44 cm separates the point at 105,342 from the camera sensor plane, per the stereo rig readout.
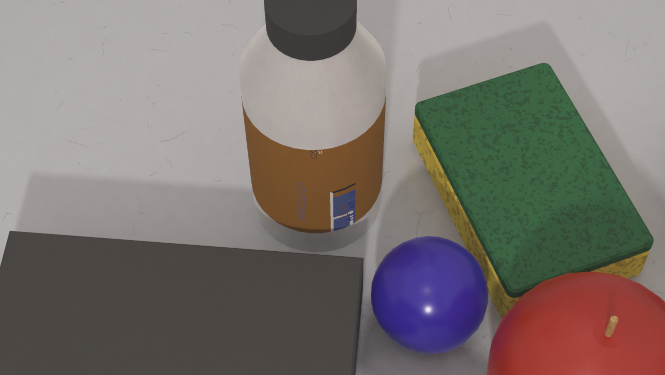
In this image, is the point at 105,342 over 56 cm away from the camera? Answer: no
